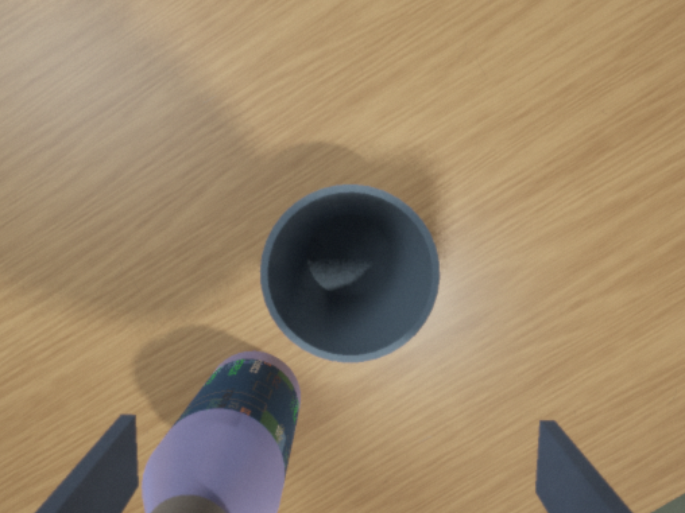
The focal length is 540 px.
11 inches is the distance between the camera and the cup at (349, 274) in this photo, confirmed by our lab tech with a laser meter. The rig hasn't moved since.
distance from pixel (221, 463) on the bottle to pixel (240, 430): 0.6 inches
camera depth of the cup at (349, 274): 11 inches
